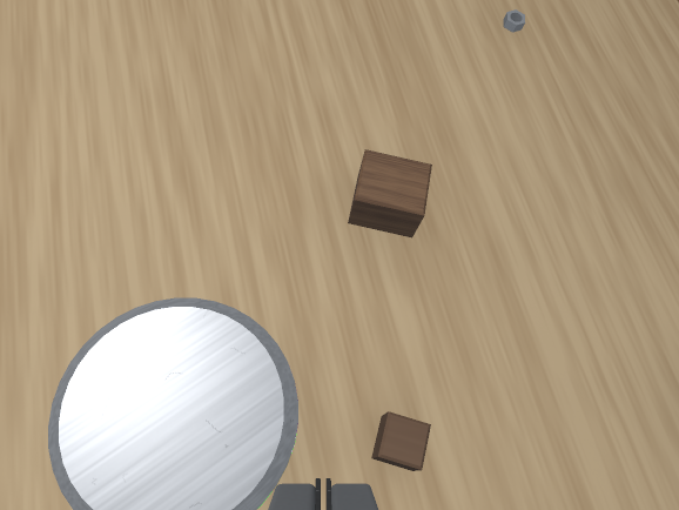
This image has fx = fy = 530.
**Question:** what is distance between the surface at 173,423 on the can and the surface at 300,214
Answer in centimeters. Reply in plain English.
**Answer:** roughly 18 cm

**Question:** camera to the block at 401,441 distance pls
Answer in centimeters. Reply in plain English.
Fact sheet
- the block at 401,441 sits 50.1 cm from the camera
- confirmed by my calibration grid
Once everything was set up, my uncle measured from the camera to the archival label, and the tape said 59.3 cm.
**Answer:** No need to estimate: it's 50.1 cm.

